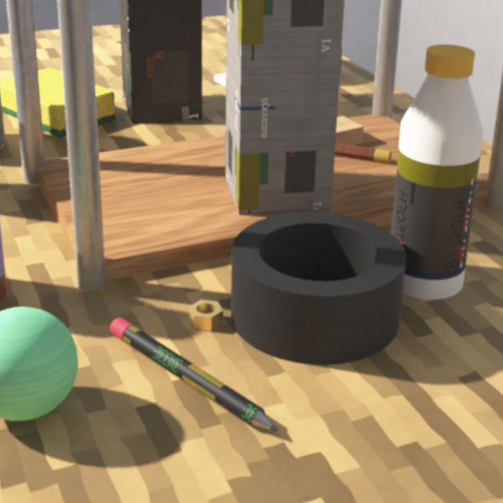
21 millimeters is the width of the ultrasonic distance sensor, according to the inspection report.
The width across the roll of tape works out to 105 millimeters.
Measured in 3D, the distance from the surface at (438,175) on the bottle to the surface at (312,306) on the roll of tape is 123 millimeters.
